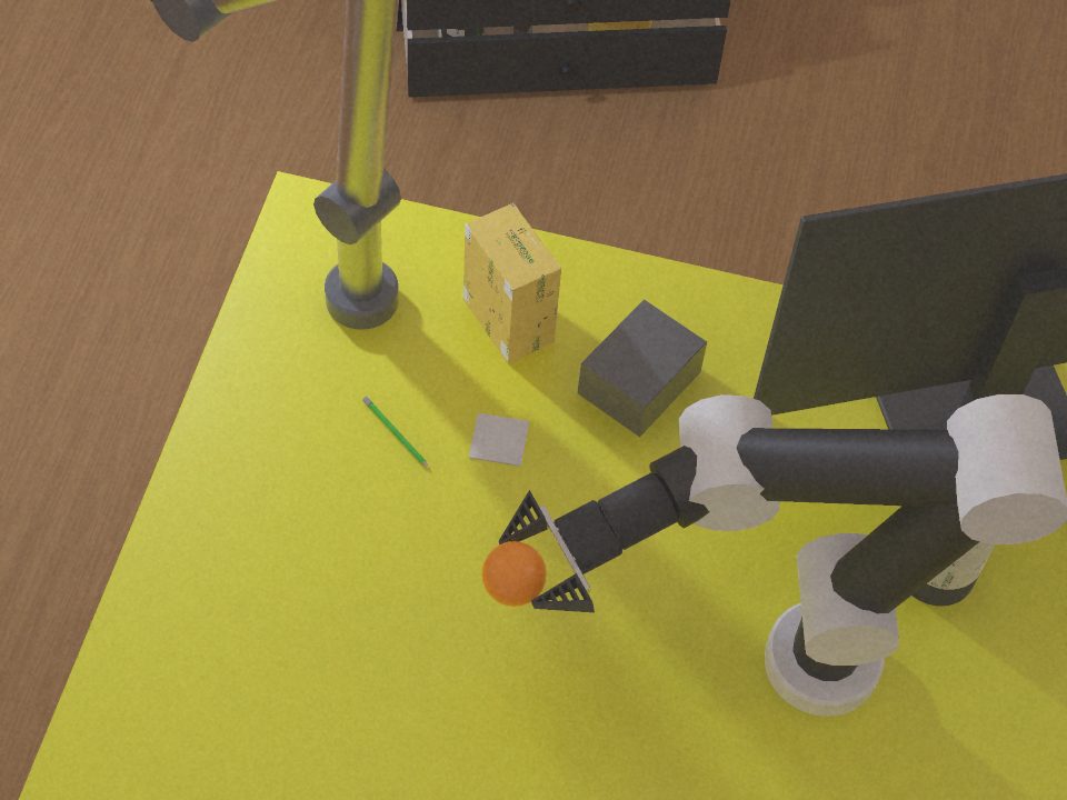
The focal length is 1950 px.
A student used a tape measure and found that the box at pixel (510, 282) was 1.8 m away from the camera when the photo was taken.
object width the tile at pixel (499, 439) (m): 0.05
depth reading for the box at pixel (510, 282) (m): 1.8
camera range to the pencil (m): 1.85
